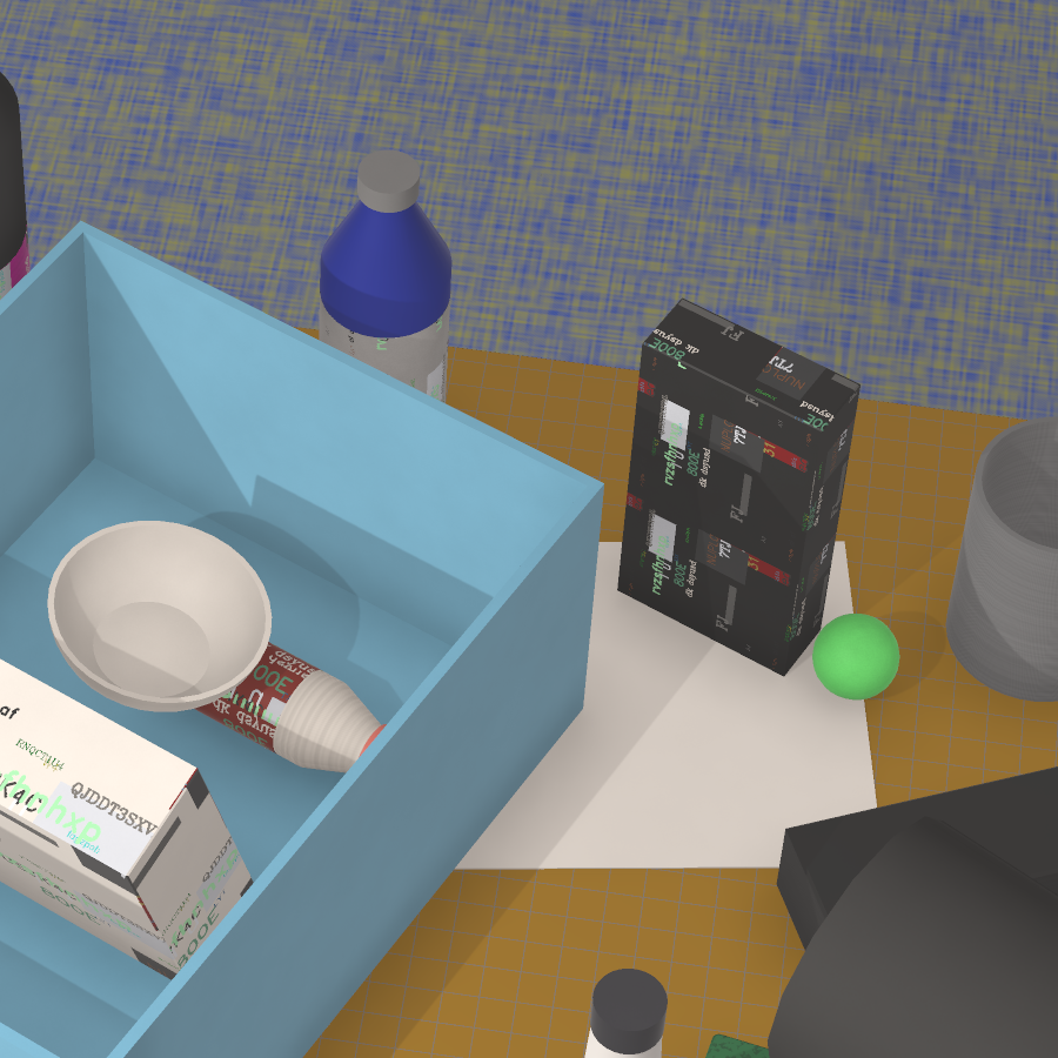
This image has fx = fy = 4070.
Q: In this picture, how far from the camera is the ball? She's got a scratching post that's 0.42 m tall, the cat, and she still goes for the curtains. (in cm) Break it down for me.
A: Real size: about 4.2 cm
Edge pixels: (812, 656), (898, 656)
Size in the image = 898 - 812 = 86 px
Distance from the camera = focal length * real size / size in the image = 4070 * 4.2 / 86 = 198.8 cm
